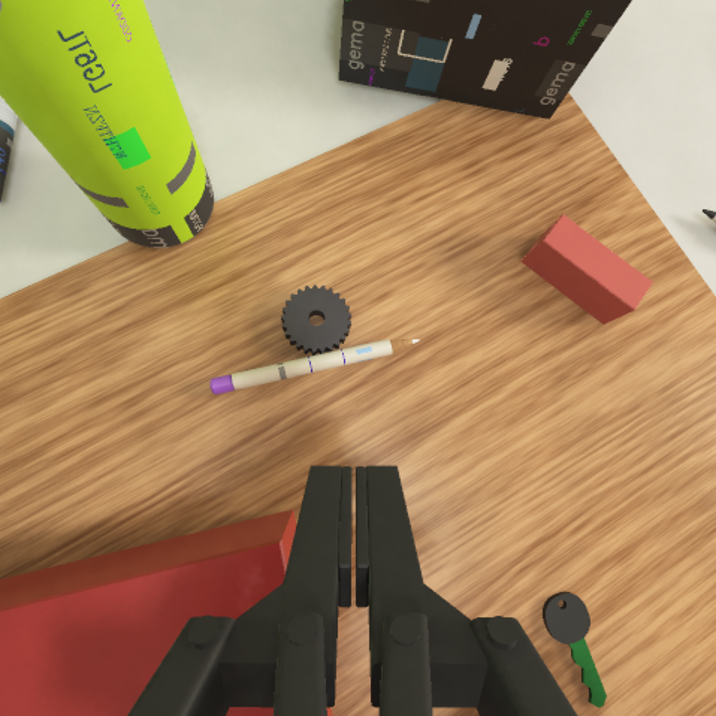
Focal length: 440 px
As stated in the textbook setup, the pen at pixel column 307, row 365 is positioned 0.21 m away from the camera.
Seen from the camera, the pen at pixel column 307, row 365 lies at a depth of 0.21 m.
